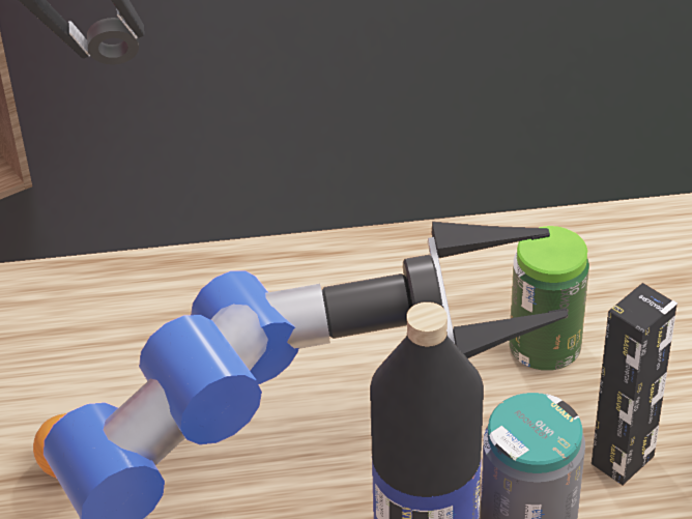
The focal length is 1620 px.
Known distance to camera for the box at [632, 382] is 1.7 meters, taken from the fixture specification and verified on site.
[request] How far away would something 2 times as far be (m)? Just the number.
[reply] 3.4
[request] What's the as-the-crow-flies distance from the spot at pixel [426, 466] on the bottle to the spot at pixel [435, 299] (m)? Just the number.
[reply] 0.22
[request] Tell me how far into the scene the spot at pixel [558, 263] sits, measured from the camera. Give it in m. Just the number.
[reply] 1.84
